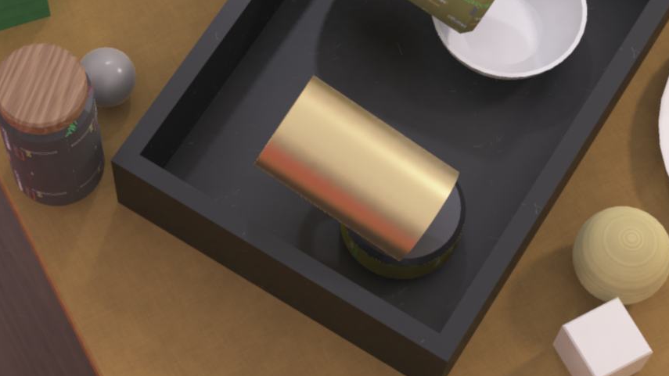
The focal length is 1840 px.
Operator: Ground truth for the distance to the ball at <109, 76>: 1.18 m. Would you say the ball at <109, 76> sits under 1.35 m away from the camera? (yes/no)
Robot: Yes
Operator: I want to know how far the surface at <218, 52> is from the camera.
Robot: 1.17 m
